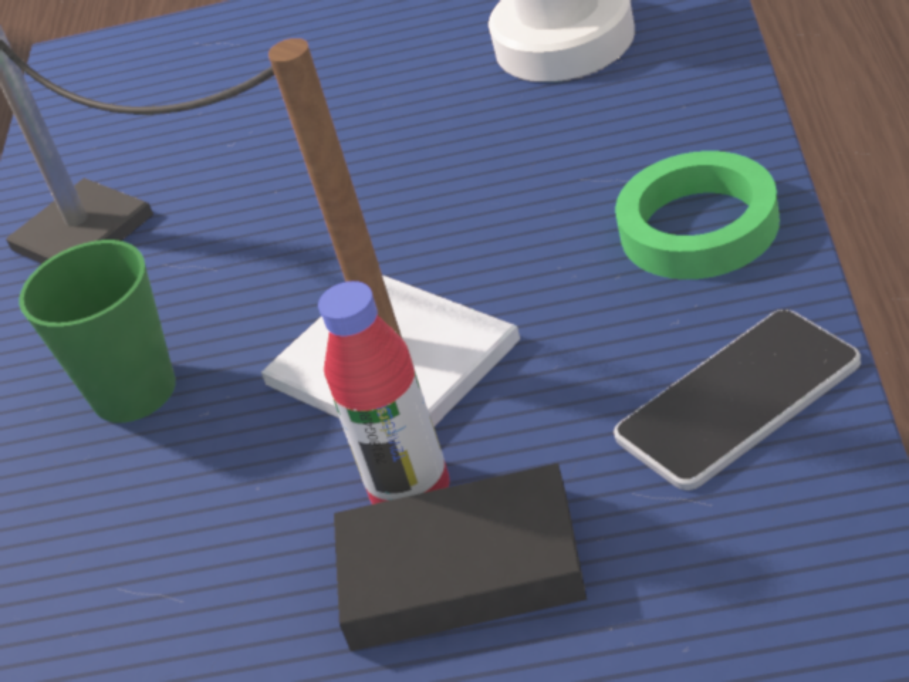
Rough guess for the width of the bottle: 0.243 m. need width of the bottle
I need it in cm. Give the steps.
Distance from the camera ≈ 95.9 cm
Endpoints: (335, 404), (416, 377)
Size in pixels = sqrt((416 - 335)^2 + (404 - 377)^2) = 85 px
Focal length ≈ 1710 px
Physical size = distance from the camera * size in pixels / focal length = 95.9 * 85 / 1710 = 4.8 cm
